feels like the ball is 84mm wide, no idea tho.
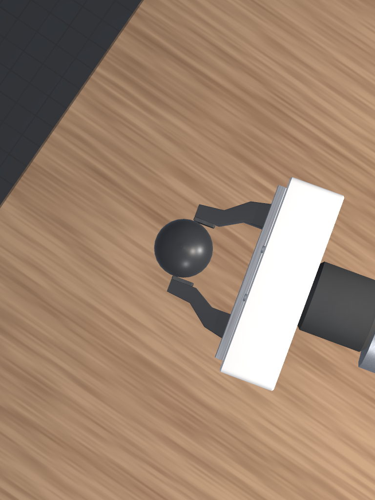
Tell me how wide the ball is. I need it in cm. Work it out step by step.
Distance from the camera ≈ 90.0 cm
Endpoints: (154, 248), (212, 248)
Size in pixels = 212 − 154 = 58 px
Focal length ≈ 1340 px
Actual size = distance from the camera × size in pixels / focal length = 90.0 × 58 / 1340 = 3.9 cm
